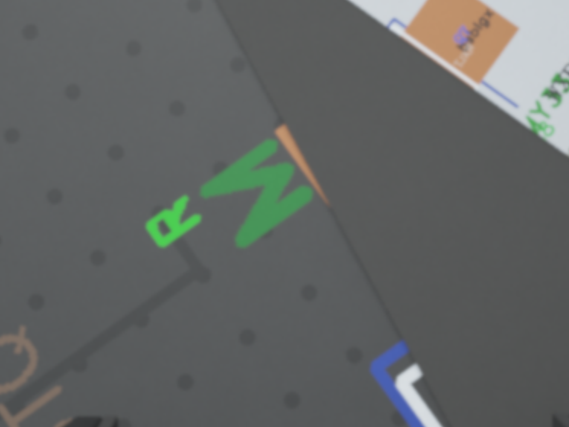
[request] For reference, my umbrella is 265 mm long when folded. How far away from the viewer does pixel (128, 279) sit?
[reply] About 114 mm.
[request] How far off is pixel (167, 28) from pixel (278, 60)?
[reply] 21 mm or so.
